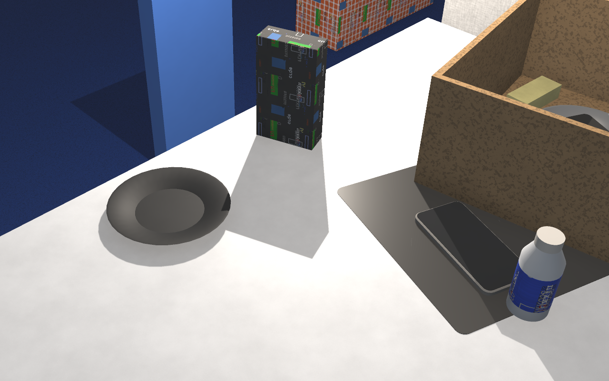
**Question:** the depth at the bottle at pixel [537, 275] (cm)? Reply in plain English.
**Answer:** Measured from the camera, the bottle at pixel [537, 275] is 77.5 centimetres away.

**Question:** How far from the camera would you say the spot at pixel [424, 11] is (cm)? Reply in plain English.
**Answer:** Measured from the camera, the spot at pixel [424, 11] is 330.1 centimetres away.

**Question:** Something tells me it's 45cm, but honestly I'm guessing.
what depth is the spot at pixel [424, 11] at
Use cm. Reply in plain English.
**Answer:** The depth of the spot at pixel [424, 11] is 330.1 centimetres.

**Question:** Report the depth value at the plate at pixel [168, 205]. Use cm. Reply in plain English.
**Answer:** The distance from the camera to the plate at pixel [168, 205] is 94.8 centimetres.

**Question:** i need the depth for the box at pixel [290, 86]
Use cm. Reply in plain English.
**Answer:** Relative to the camera, the box at pixel [290, 86] sits at a depth of 101.6 centimetres.

